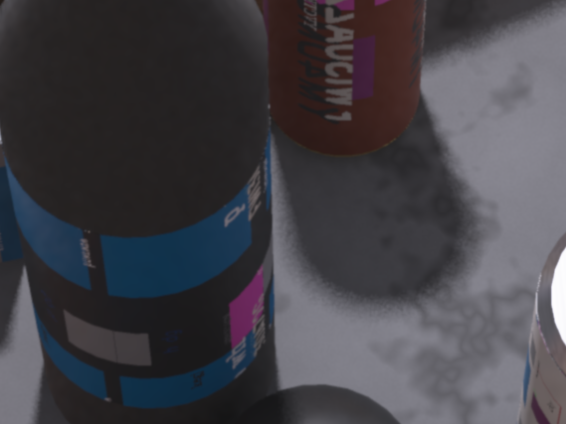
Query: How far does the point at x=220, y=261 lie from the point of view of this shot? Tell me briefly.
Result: The point at x=220, y=261 is at a depth of 80.1 centimetres.
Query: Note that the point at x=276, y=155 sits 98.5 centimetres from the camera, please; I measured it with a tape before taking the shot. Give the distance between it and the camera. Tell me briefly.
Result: The z-distance from the camera to the point at x=276, y=155 is 98.5 centimetres.
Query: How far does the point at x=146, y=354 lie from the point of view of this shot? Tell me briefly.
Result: The distance between the lens and the point at x=146, y=354 is 85.9 centimetres.
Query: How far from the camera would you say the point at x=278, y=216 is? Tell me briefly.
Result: The distance between the lens and the point at x=278, y=216 is 97.3 centimetres.
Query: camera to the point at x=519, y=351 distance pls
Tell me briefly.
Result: Along the camera's viewing axis, the point at x=519, y=351 is 94.7 centimetres out.
